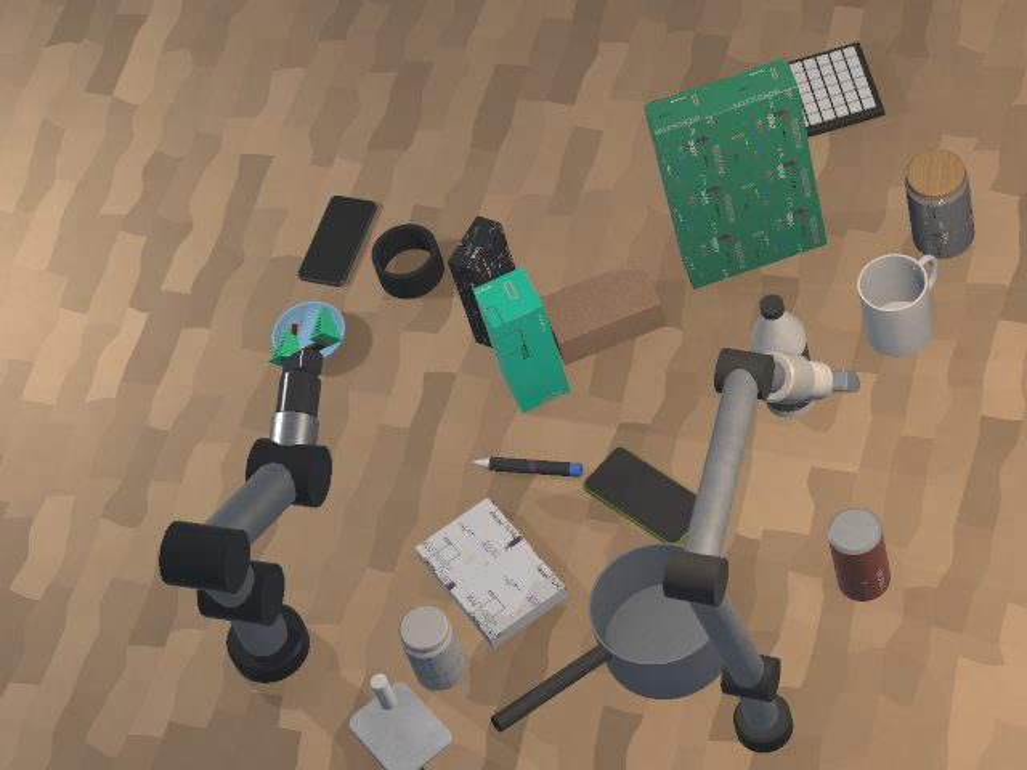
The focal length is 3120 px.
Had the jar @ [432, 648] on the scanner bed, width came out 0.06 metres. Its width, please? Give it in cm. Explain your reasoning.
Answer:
True size = 6.0 cm (given)
Answer: 6.0 cm
